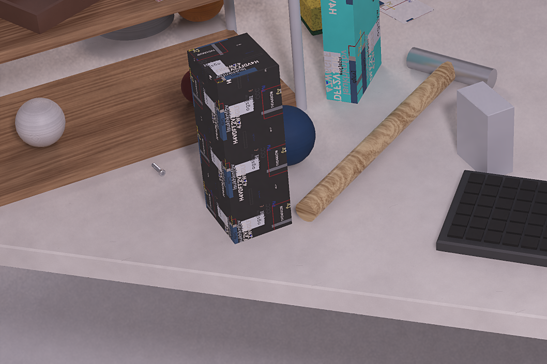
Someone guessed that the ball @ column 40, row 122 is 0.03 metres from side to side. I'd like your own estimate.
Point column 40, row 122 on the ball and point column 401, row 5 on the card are 0.53 metres apart.
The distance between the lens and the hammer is 1.64 metres.
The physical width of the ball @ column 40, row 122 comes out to 0.06 metres.
